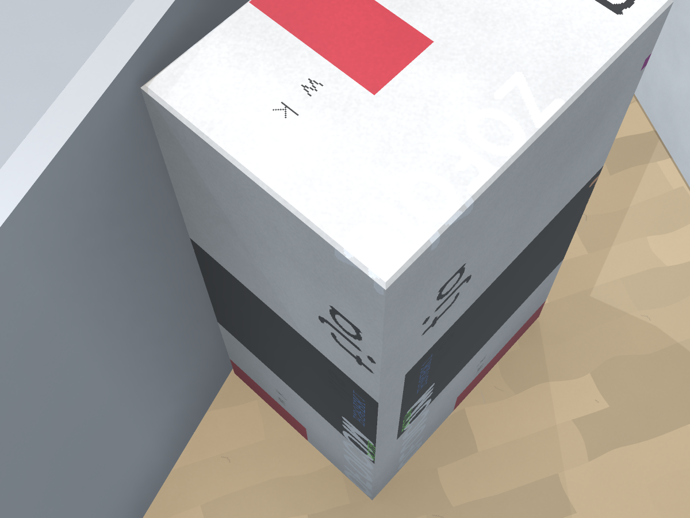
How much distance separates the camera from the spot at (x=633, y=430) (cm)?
I'd say 32.3 cm.
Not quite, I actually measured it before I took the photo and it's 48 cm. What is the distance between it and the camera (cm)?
It's 48 cm away.
